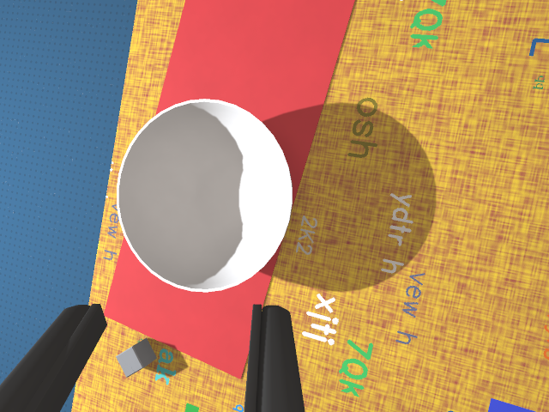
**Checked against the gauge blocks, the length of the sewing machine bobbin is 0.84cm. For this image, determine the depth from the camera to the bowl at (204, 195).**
42.5cm

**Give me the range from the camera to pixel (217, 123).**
38.6cm

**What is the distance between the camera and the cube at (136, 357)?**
42.4cm

